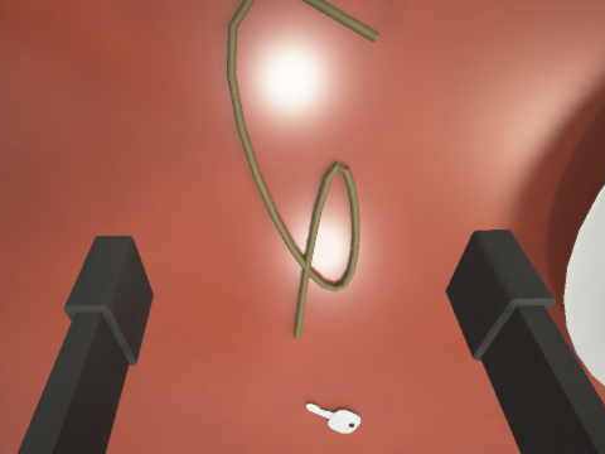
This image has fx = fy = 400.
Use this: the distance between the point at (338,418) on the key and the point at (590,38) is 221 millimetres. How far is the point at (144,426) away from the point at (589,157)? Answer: 280 millimetres
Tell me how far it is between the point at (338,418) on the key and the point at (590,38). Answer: 221 millimetres
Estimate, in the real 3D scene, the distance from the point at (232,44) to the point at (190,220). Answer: 81 millimetres
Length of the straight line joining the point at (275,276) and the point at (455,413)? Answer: 140 millimetres
